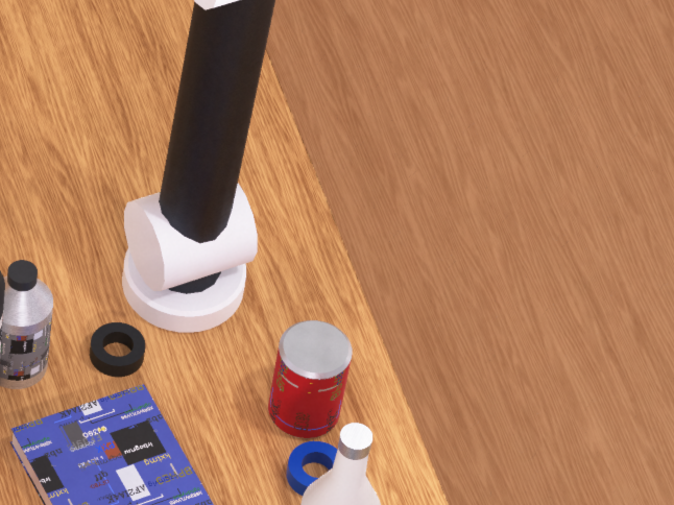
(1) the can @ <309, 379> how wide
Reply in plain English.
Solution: 0.07 meters wide.
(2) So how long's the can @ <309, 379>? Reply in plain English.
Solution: 0.12 meters end to end.
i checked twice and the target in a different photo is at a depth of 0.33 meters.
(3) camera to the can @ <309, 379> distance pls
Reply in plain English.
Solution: The camera is 3.68 meters from the can @ <309, 379>.
